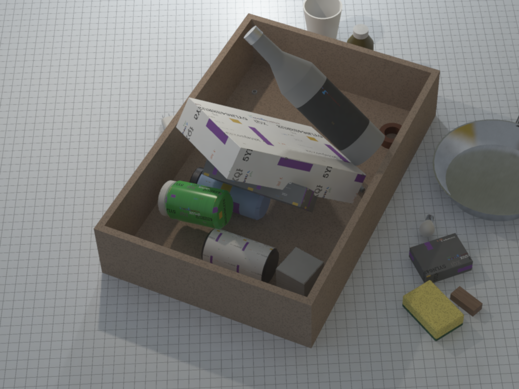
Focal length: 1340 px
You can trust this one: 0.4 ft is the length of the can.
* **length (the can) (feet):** 0.4
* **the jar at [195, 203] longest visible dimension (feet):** 0.4
